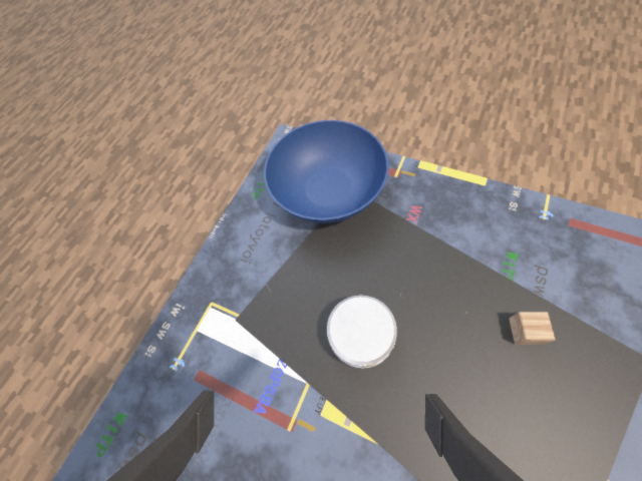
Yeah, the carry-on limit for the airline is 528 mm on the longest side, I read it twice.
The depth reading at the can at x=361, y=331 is 408 mm.
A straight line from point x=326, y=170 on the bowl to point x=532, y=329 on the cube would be 363 mm long.
